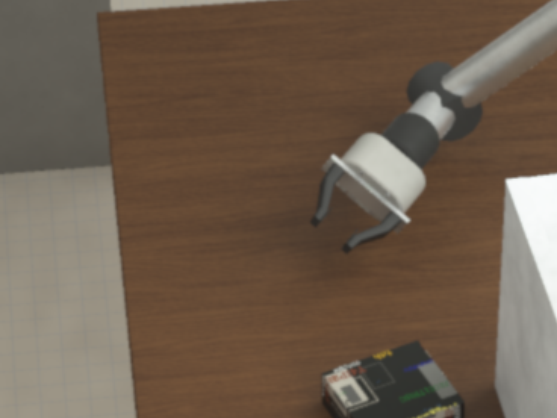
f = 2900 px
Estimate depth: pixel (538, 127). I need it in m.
roughly 3.15 metres
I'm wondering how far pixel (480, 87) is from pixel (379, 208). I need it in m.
roughly 0.19 metres
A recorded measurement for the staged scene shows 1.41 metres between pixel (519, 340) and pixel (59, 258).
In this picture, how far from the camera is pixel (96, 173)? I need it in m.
roughly 4.14 metres
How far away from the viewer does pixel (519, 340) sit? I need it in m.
roughly 2.7 metres
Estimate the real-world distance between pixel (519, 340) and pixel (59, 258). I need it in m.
1.41 metres
